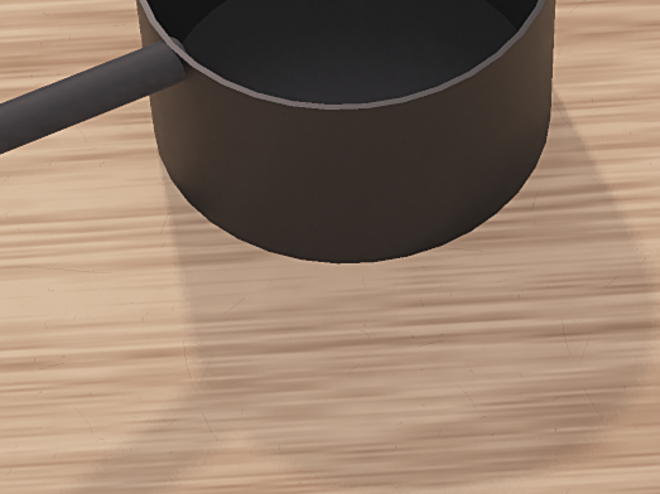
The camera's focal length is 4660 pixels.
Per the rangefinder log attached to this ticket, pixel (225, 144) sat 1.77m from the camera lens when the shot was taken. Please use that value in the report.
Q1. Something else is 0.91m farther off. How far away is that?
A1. 2.68m

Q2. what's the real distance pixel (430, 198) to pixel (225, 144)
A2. 0.08m

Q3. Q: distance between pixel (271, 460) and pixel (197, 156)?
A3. 0.13m

